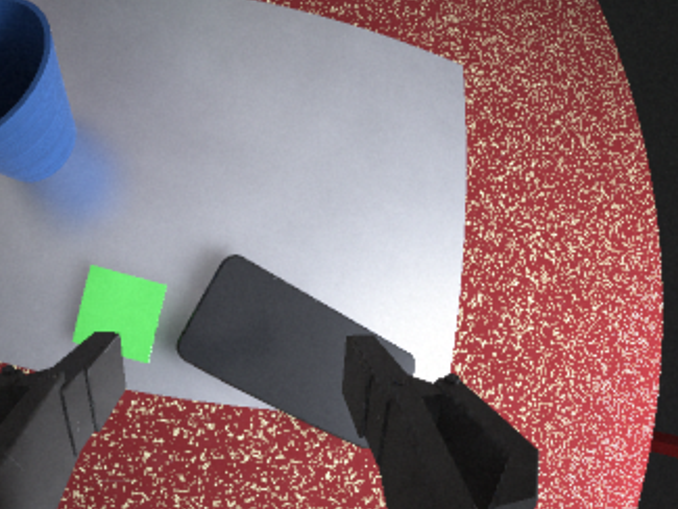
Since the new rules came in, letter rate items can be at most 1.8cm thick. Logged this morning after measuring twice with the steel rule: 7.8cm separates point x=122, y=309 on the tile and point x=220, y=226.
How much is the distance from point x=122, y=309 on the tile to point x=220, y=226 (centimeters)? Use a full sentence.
Measured point to point, point x=122, y=309 on the tile and point x=220, y=226 are 7.8cm apart.
